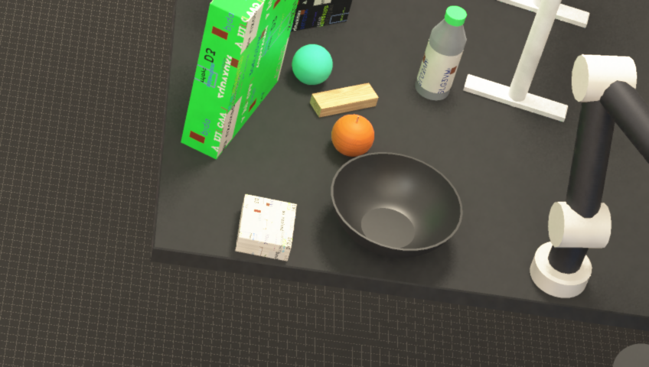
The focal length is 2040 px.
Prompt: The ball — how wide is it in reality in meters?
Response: 0.06 m

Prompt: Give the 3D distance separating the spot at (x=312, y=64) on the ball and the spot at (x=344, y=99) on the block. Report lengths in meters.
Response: 0.07 m

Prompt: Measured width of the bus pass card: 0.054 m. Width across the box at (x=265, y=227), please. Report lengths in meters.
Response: 0.07 m

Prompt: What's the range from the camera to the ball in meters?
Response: 3 m

